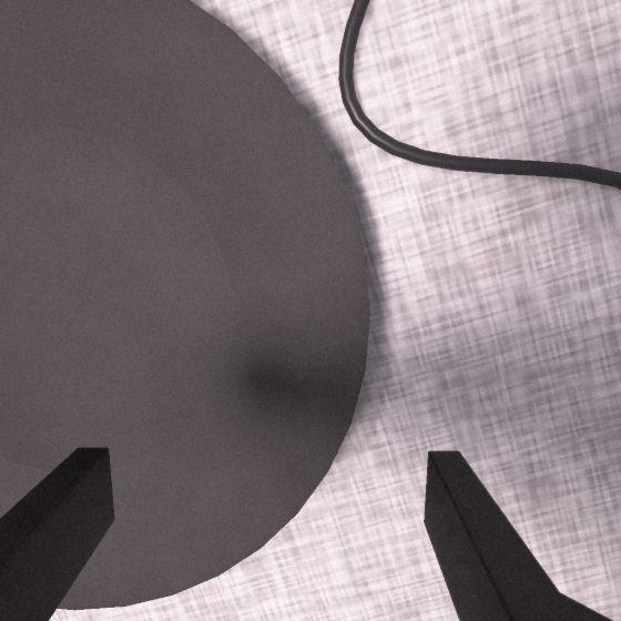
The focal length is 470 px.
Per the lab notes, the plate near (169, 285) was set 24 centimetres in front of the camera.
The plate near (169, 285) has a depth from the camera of 24 centimetres.
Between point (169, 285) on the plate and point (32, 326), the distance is 8 centimetres.
